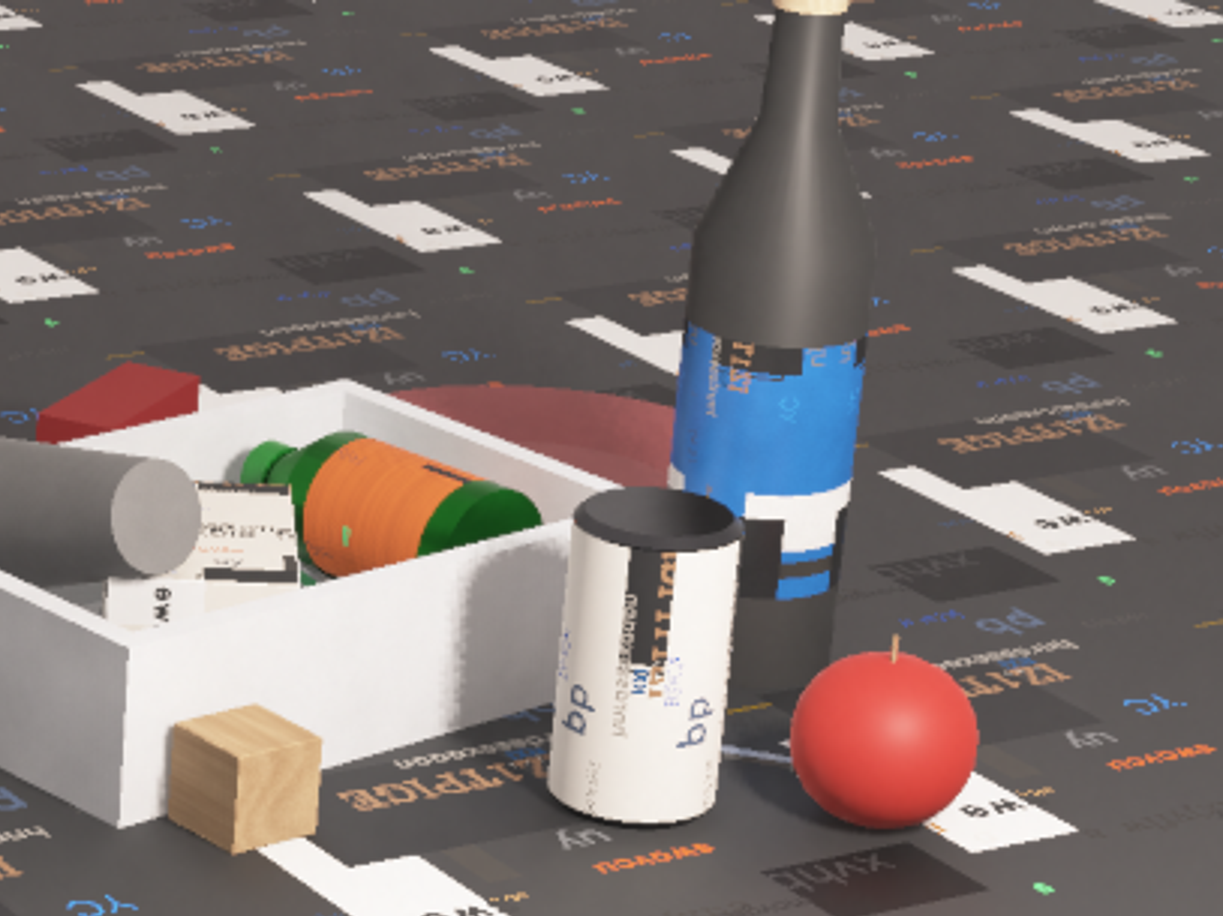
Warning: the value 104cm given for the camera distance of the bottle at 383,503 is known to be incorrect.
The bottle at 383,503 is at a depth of 199cm.
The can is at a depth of 183cm.
